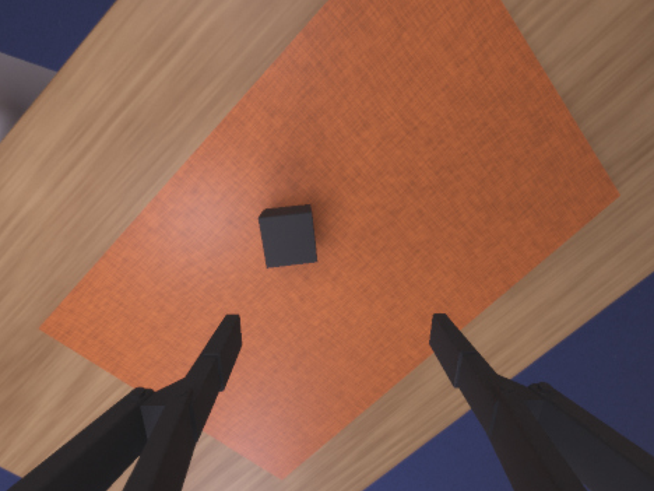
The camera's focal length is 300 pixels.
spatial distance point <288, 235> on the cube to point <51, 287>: 23 cm
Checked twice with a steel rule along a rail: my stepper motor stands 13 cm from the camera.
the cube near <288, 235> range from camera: 24 cm
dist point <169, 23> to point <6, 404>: 40 cm
